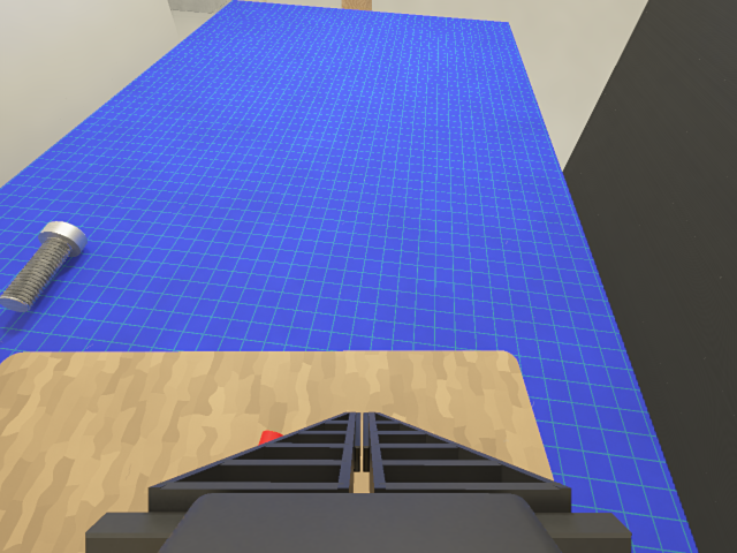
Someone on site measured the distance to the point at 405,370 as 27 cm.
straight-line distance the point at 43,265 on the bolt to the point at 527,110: 58.5 cm
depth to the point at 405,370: 27 cm
